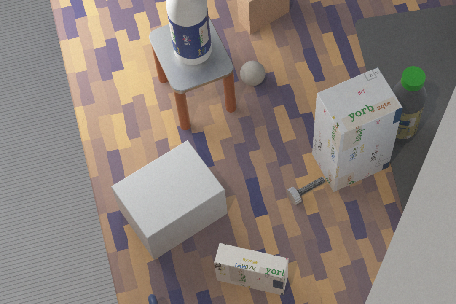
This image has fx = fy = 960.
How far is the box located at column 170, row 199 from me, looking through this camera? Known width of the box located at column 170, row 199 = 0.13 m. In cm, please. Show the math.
True span = 13.0 cm (given)
Opposite edges: (129, 225), (211, 172)
Apparent span = √((211 − 129)² + (225 − 172)²) = 98 px
Depth = focal length × true span ÷ apparent span = 960 × 13.0 ÷ 98 = 127.3 cm
